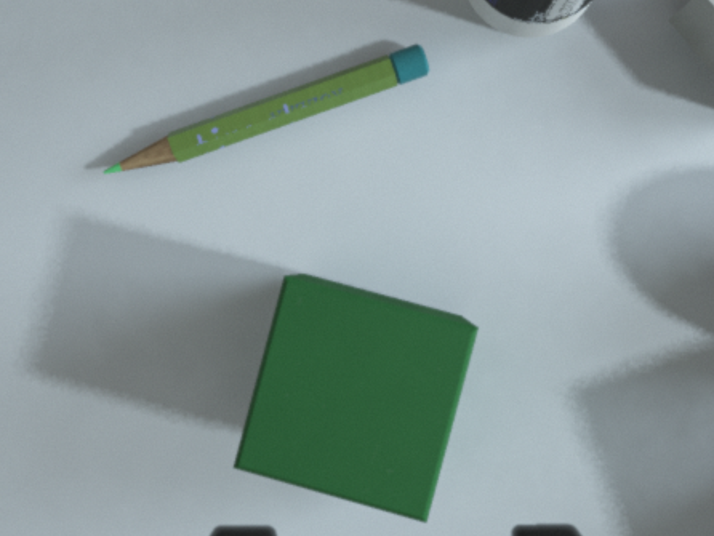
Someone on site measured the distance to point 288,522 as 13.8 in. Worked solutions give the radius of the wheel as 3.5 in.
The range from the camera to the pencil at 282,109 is 13.3 in.
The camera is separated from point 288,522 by 13.8 in.
